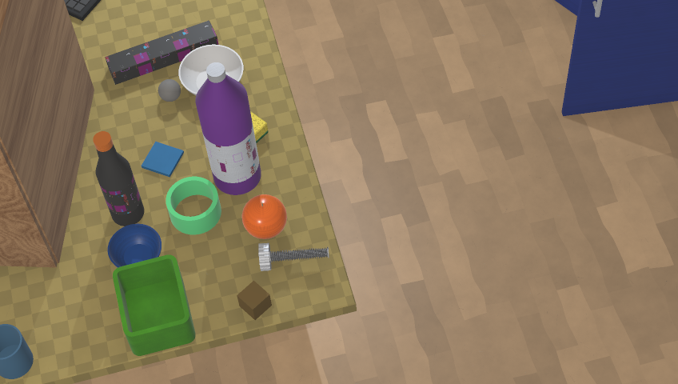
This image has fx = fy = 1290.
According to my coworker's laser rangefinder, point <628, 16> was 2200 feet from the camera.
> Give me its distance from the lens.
Roughly 9.5 feet. The 2200 feet figure must have the wrong number or unit.
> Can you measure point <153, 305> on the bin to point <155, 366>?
about 2.3 feet
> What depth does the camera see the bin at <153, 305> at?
about 7.3 feet
